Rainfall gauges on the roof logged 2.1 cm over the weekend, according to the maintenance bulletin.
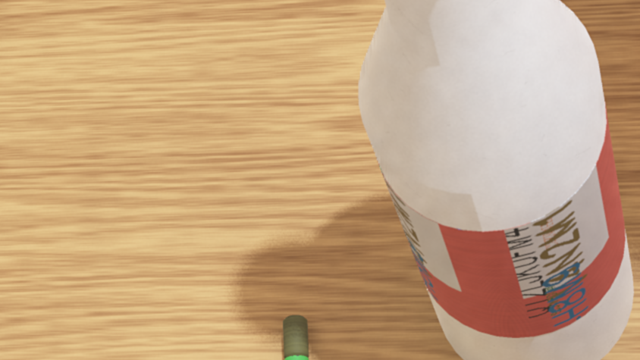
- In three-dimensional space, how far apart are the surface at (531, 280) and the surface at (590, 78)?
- Close to 7.1 cm.
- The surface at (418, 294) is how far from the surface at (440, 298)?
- Around 5.6 cm, point to point.
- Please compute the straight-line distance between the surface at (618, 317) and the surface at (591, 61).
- About 12.9 cm, straight-line.
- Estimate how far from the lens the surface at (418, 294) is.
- Close to 67.6 cm.
